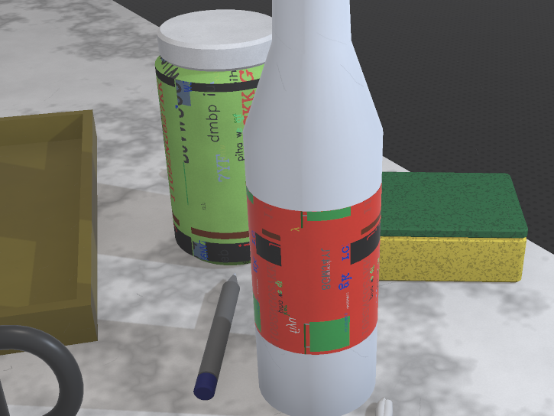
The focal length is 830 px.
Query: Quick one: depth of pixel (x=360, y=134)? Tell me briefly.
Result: Approximately 335 mm.
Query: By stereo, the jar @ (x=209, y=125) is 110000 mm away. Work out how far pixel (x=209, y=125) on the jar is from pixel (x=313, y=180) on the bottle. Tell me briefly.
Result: Roughly 148 mm.
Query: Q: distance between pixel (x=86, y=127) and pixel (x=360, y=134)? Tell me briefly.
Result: approx 367 mm
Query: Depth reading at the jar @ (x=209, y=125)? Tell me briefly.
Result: That 110000 mm doesn't fit this picture. I'd estimate 469 mm.
